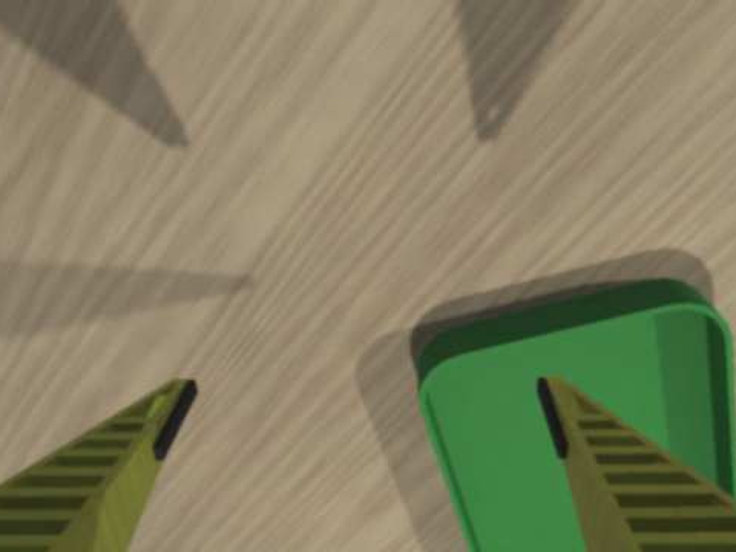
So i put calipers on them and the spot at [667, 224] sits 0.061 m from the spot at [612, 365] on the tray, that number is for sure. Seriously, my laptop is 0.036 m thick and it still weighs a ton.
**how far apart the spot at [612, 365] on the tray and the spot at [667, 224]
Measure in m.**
It's 0.061 meters.

